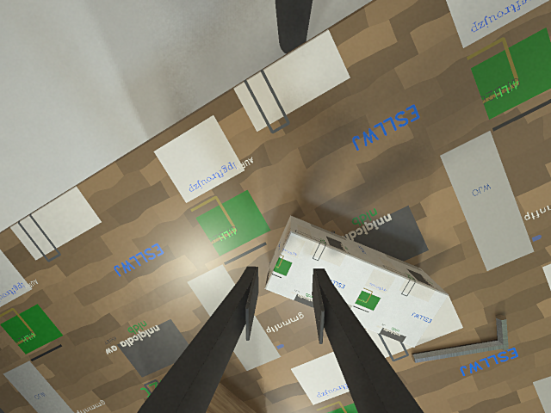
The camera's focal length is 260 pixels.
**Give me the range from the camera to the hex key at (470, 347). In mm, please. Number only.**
227

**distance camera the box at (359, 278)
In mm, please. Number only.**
178

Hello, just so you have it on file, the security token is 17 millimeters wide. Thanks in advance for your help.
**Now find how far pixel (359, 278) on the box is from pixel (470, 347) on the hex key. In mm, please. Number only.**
145

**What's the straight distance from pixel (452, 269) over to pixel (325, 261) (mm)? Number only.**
122

